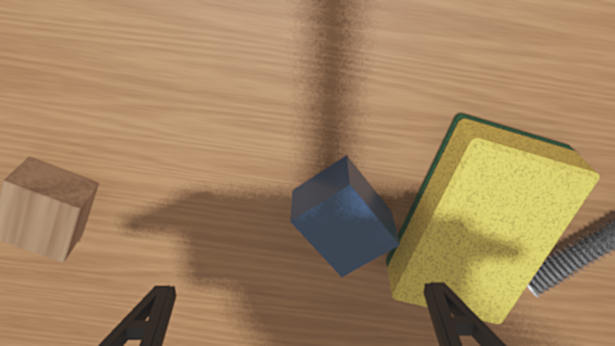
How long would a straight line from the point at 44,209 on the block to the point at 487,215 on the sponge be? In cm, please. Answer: I get 20 cm.
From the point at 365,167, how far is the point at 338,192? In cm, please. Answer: It's about 3 cm.
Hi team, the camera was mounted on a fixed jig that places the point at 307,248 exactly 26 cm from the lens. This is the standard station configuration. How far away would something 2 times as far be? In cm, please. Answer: It works out to 52 cm.
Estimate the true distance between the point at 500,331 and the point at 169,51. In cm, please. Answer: 23 cm
